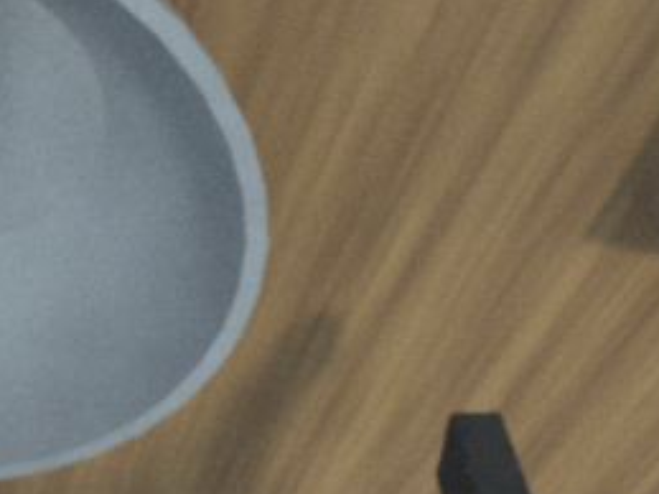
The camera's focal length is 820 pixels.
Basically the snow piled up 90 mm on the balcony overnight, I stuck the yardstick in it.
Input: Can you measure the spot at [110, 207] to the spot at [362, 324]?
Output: They're about 66 mm apart.
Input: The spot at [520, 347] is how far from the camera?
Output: 197 mm from the camera.
